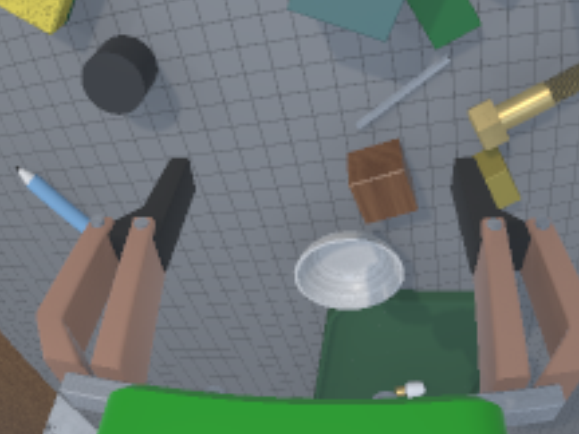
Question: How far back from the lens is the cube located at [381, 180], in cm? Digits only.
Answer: 34.5

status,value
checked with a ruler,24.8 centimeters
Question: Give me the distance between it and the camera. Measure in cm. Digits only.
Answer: 24.8

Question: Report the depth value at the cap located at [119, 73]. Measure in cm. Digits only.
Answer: 22.8

